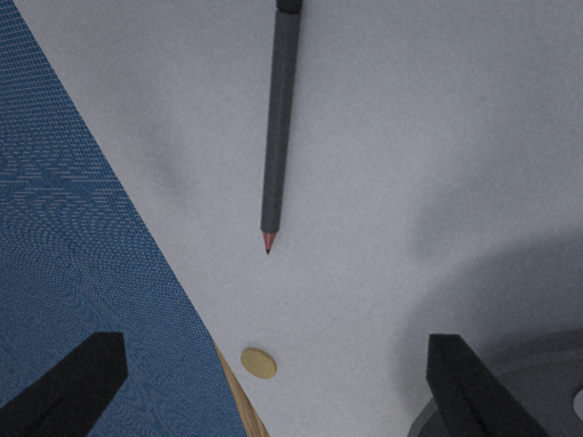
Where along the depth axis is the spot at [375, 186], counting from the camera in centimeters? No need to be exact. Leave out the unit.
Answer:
14
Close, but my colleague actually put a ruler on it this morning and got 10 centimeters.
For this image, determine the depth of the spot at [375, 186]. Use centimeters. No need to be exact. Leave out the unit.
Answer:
10
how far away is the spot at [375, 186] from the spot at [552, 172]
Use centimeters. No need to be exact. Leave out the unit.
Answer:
4
